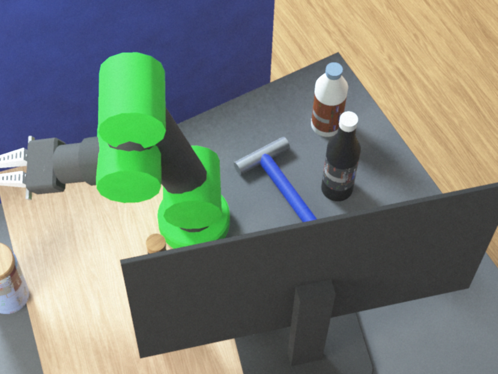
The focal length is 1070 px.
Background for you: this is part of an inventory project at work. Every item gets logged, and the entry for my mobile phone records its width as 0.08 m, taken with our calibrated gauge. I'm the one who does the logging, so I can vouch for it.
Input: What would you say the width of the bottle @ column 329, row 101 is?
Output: 0.06 m
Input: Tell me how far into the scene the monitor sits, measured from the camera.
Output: 1.6 m
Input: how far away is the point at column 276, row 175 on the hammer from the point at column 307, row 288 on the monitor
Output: 0.44 m
